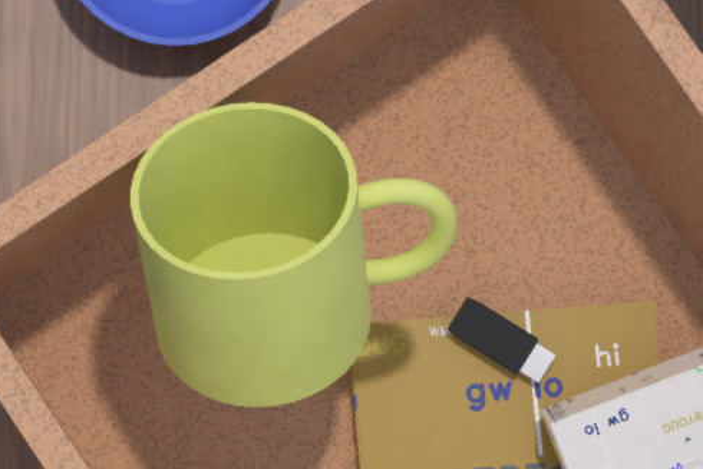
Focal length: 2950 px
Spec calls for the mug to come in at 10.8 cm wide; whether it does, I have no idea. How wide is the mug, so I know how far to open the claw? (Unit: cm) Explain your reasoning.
Distance ≈ 114.2 cm
Edge pixels: (149, 149), (368, 333)
Span in pixels = √((368 − 149)² + (333 − 149)²) = 286 px
Real span = distance × span in pixels / focal length = 114.2 × 286 / 2950 = 11.1 cm
